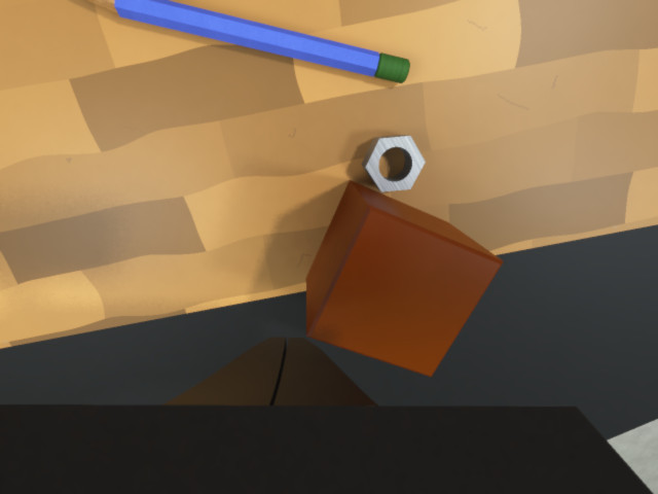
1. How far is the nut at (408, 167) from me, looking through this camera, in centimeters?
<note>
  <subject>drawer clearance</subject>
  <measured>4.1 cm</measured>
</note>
18 cm
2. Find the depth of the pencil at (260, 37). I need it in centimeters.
15 cm
